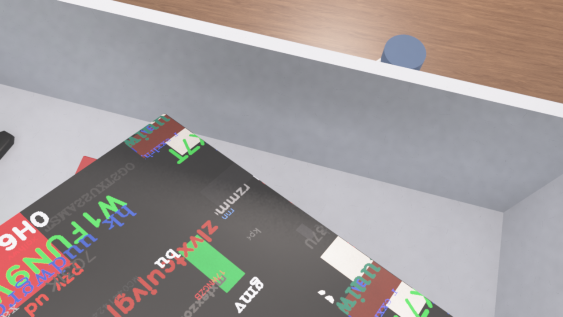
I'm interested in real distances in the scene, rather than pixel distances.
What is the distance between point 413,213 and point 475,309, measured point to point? 96 millimeters
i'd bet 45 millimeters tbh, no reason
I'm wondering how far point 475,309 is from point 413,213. 96 millimeters
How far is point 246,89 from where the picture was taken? 356 millimeters
